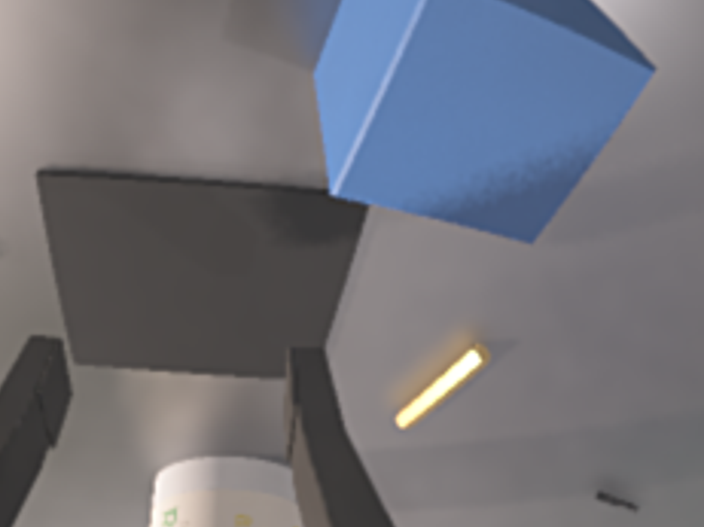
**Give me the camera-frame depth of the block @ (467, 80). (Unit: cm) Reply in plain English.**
The camera depth at the block @ (467, 80) is 8.4 cm.

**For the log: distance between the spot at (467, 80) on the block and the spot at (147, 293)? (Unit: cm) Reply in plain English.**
The Euclidean distance from the spot at (467, 80) on the block to the spot at (147, 293) measures 11.3 cm.

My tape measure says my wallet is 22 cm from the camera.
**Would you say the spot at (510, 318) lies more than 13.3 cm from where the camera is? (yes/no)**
Yes.

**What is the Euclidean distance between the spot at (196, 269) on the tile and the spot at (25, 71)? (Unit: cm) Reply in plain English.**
The Euclidean distance from the spot at (196, 269) on the tile to the spot at (25, 71) measures 6.8 cm.

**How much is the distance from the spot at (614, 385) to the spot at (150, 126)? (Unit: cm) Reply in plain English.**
The 3D distance between the spot at (614, 385) and the spot at (150, 126) comes to 19.7 cm.

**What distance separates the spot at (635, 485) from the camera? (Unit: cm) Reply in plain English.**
The z-distance from the camera to the spot at (635, 485) is 32.7 cm.

